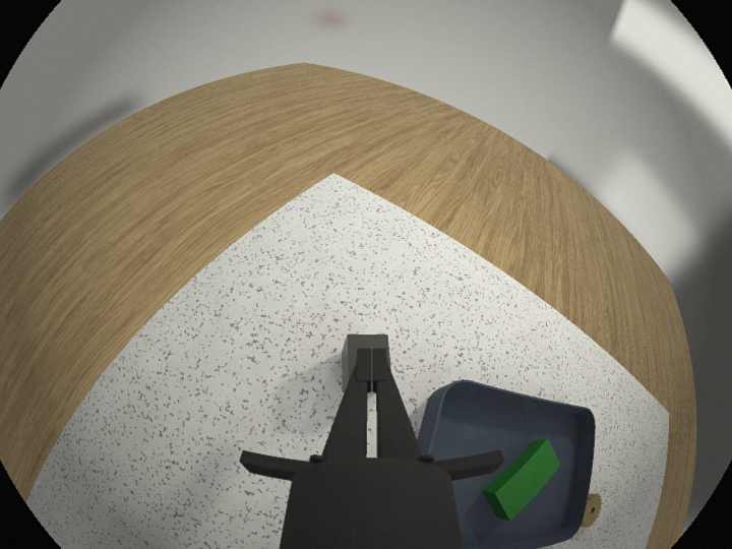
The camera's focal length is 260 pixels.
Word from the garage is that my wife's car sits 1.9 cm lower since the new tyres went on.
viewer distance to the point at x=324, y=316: 22.7 cm
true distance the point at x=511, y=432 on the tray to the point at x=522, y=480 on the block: 5.2 cm
